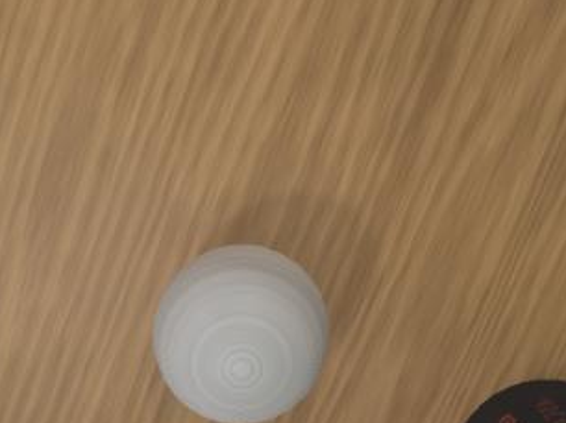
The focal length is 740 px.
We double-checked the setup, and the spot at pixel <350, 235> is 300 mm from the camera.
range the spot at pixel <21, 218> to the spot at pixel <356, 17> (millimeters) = 152
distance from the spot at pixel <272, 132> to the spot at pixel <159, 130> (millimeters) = 44
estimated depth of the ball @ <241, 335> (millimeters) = 241
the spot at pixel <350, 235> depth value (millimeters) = 300
